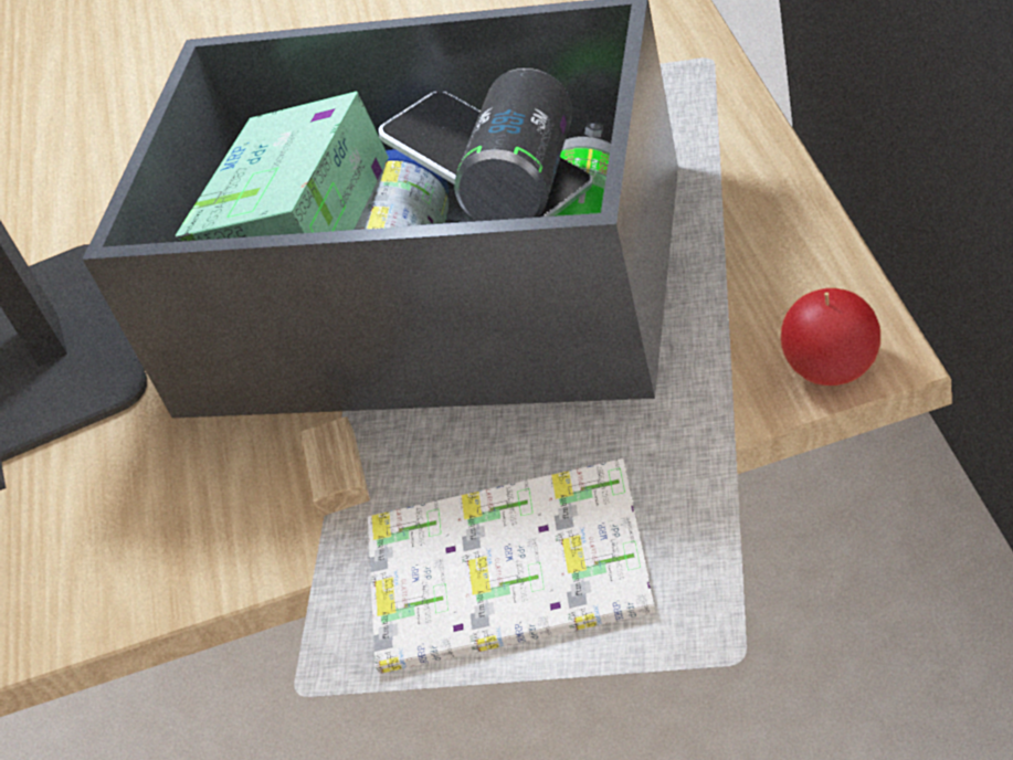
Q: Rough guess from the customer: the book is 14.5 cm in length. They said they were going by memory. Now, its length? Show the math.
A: Distance ≈ 102.7 cm
Opposite edges: (372, 594), (638, 535)
Span in pixels = √((638 − 372)² + (594 − 535)²) = 272 px
Focal length ≈ 1540 px
Real span = distance × span in pixels / focal length = 102.7 × 272 / 1540 = 18.1 cm
